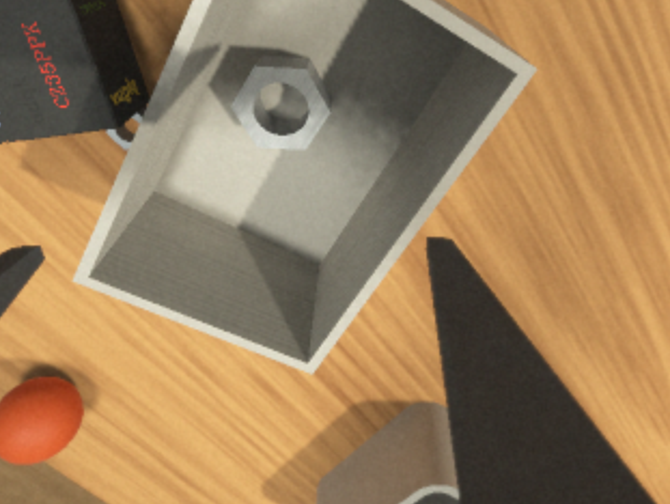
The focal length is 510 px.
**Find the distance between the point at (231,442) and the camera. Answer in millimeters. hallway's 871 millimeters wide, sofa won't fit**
330mm

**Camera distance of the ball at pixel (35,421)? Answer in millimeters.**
272mm

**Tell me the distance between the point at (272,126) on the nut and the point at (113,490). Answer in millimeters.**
272mm

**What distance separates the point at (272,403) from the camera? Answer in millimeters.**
310mm

